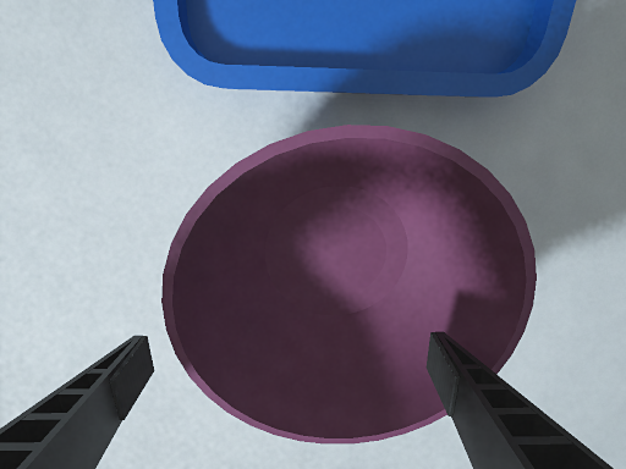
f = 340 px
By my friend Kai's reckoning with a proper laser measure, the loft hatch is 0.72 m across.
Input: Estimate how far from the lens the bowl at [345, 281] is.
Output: 0.147 m
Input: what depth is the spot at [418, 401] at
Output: 0.125 m
